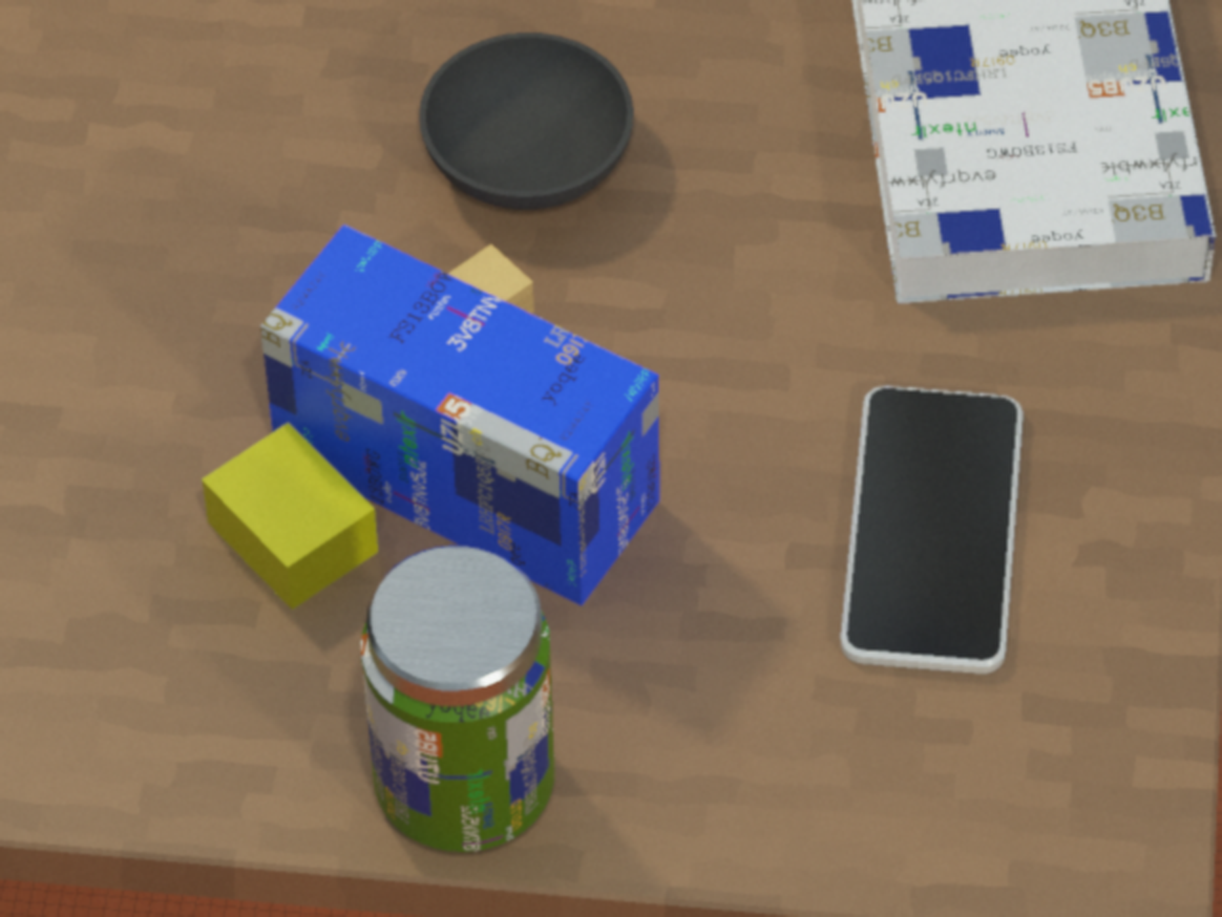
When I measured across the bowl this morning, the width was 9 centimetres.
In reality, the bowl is 9 centimetres wide.
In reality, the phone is 6 centimetres wide.
